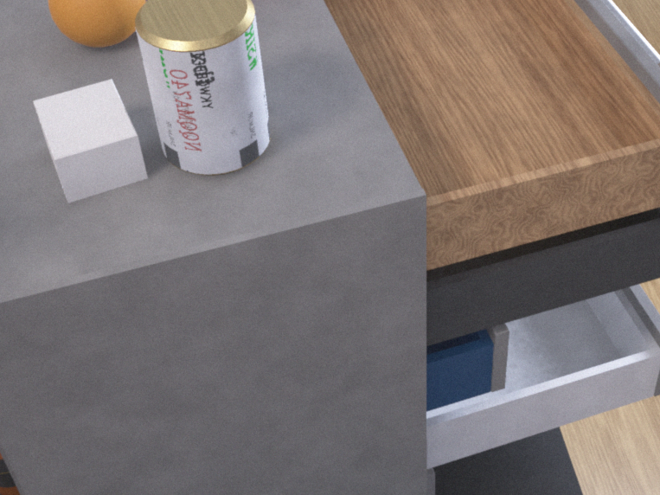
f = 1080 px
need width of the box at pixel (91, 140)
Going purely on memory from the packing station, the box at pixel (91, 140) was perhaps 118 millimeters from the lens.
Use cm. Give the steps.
Depth ≈ 69.0 cm
Edges: (50, 152), (132, 126)
Size in the image = √((132 − 50)² + (152 − 126)²) = 86 px
Actual size = depth × size in the image ÷ focal length = 69.0 × 86 ÷ 1080 = 5.5 cm
